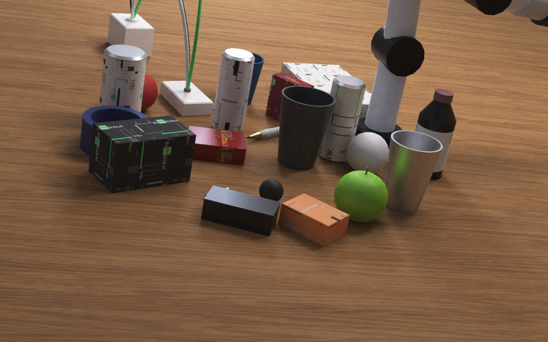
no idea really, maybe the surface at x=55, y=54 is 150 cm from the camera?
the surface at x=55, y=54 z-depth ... 171 cm
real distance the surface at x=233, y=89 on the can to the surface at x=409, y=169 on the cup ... 33 cm
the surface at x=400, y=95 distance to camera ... 151 cm
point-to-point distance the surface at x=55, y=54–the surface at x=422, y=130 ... 72 cm
